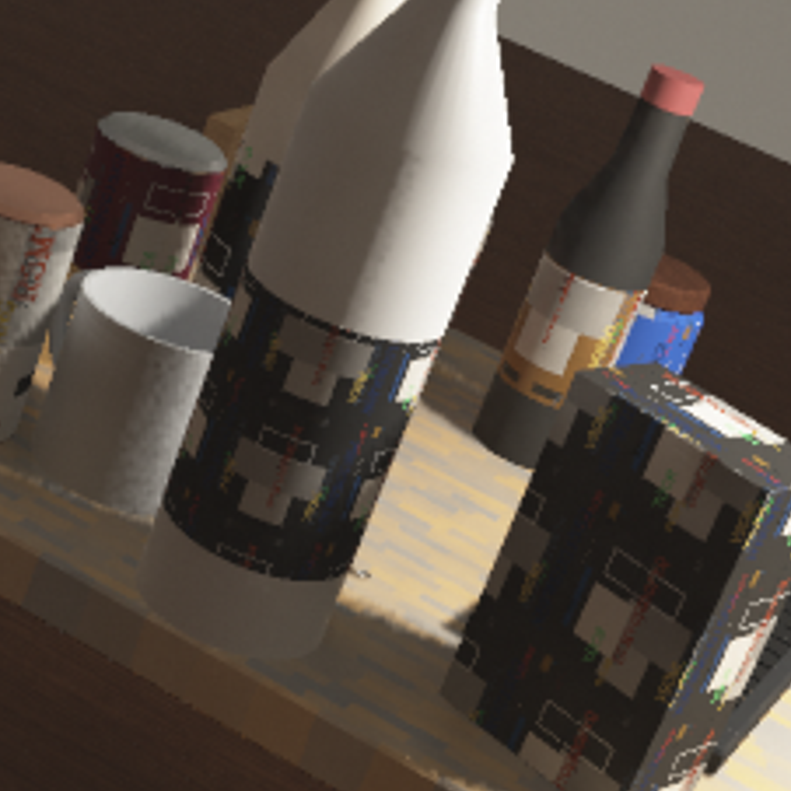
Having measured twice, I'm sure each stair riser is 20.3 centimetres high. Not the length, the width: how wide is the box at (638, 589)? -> Around 11.3 centimetres.
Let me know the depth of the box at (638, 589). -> Around 90.6 centimetres.
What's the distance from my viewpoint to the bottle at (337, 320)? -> Around 89.6 centimetres.
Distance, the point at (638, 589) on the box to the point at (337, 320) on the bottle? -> Around 16.4 centimetres.
